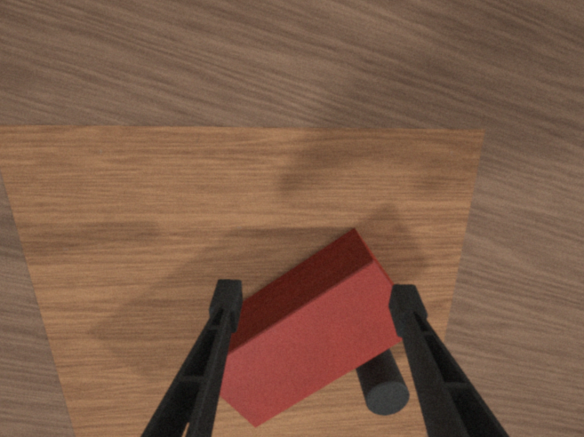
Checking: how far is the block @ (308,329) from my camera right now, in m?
Estimated at 0.184m.
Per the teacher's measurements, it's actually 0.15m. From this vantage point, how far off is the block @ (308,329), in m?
That's 0.15m.
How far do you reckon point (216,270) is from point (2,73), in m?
0.118m
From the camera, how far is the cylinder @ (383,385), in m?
0.169m from the camera.
